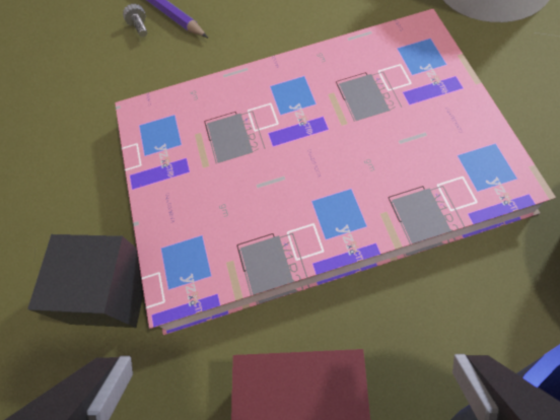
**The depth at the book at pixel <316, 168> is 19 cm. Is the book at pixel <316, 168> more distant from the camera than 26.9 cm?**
No

